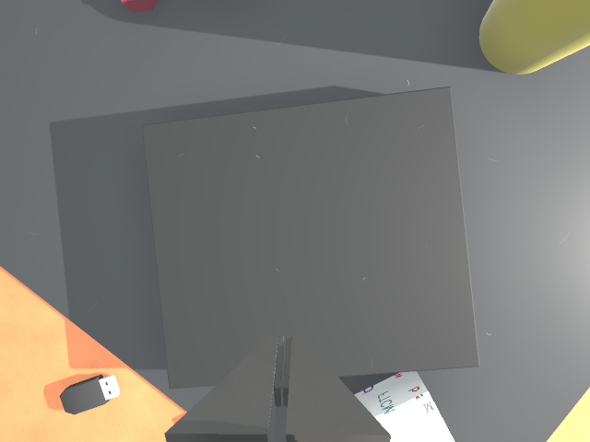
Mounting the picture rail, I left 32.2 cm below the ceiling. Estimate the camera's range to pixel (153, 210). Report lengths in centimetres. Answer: 23.1cm
